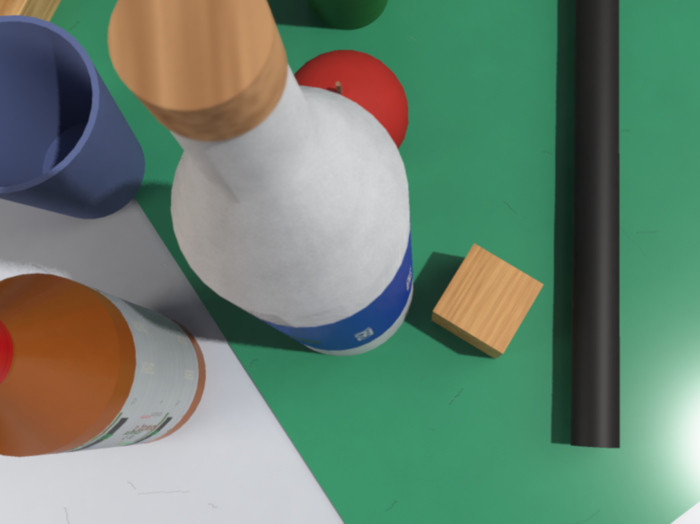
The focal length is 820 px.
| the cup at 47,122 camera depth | 44cm |
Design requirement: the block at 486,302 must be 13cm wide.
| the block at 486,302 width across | 4cm |
